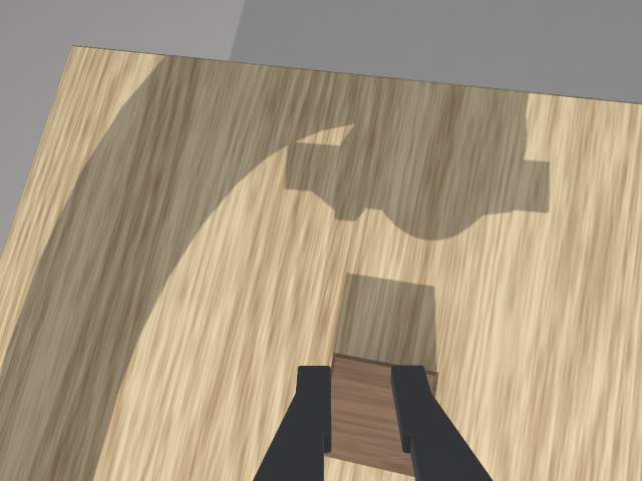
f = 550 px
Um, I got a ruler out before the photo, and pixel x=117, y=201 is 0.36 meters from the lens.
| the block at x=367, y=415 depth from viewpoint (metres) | 0.246 |
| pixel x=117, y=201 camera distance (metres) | 0.36 |
